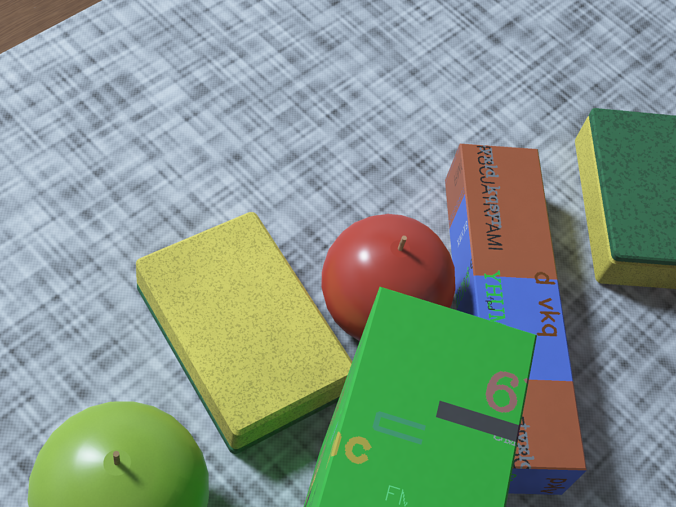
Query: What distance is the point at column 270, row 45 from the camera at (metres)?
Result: ~0.647m
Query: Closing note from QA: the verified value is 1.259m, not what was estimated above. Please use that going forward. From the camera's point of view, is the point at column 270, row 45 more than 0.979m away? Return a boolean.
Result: True
